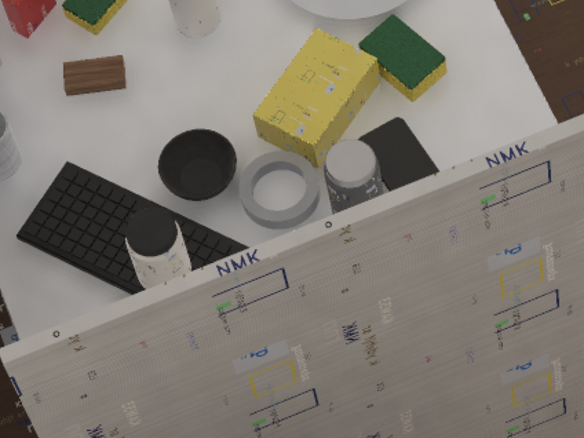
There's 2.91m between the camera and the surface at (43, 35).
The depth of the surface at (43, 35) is 2.91m.
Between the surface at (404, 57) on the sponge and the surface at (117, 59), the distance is 0.3m.
